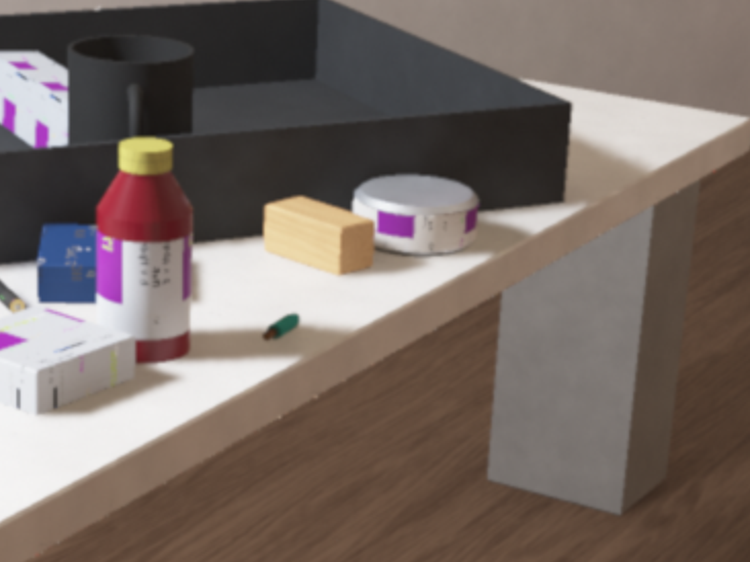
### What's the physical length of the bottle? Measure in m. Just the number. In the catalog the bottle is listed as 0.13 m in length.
0.13

